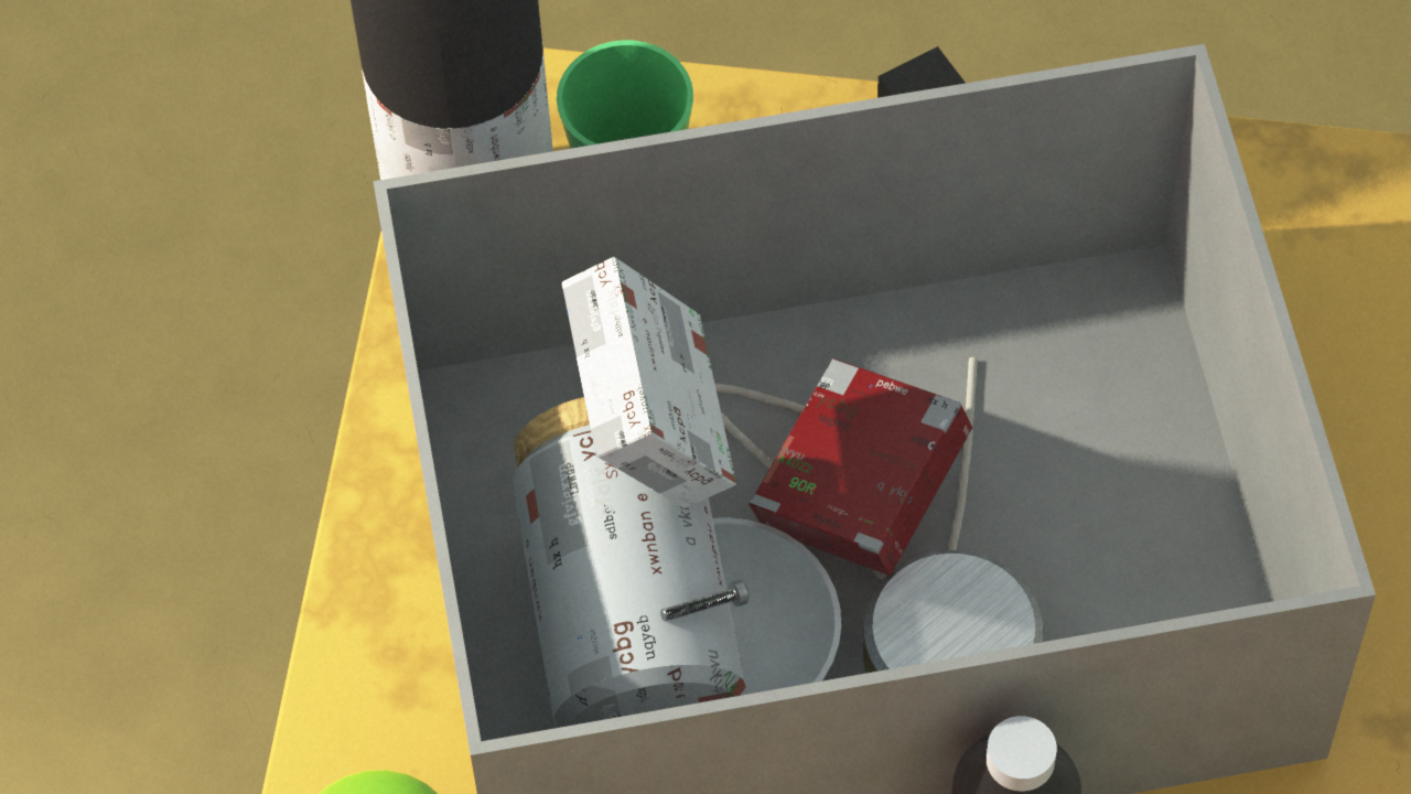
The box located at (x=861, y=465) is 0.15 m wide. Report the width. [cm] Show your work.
Physical span = 15.0 cm (as stated)
No estimate is needed, so the answer is 15.0 cm.
